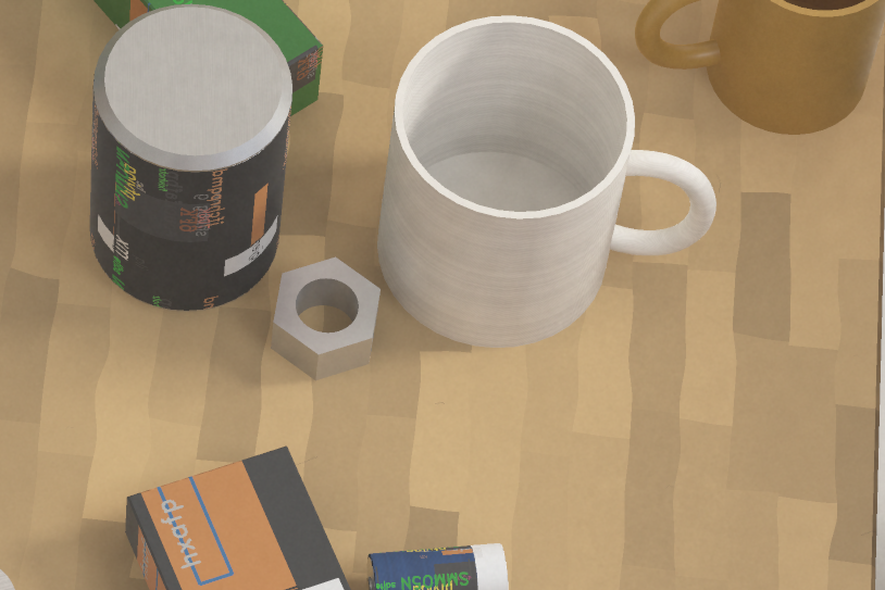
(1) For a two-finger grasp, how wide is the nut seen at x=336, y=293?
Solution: 0.04 m
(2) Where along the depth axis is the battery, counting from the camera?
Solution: 1.7 m
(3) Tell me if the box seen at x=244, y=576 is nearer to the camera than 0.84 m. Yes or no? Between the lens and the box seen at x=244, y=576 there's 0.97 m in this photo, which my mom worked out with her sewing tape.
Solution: no
